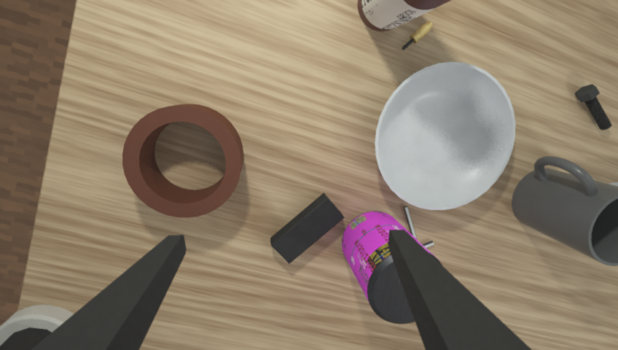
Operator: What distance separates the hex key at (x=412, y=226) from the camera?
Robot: 0.413 metres.
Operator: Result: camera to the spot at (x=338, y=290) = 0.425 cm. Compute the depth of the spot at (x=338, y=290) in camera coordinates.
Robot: Roughly 0.425 metres. The 0.425 cm figure must have the wrong number or unit.
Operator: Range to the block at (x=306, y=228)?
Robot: 0.378 metres.
